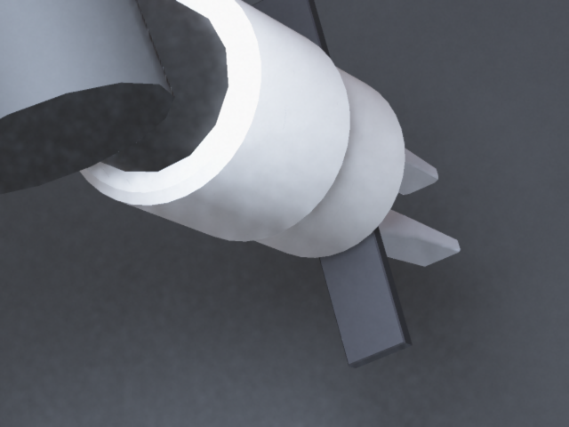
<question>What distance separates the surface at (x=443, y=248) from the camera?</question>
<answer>727 millimetres.</answer>
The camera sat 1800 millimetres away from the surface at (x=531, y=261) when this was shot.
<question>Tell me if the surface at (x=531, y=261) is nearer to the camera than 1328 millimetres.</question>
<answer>No.</answer>
